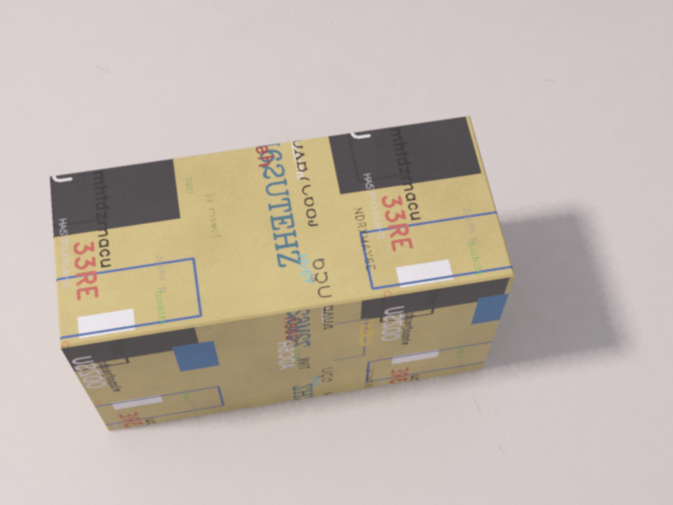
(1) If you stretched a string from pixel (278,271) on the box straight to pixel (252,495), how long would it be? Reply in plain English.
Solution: Straight line: 4 in.
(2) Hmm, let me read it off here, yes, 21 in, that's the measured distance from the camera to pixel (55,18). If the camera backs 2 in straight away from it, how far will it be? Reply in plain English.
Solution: That comes to 23 in.
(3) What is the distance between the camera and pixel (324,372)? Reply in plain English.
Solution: 17 in.
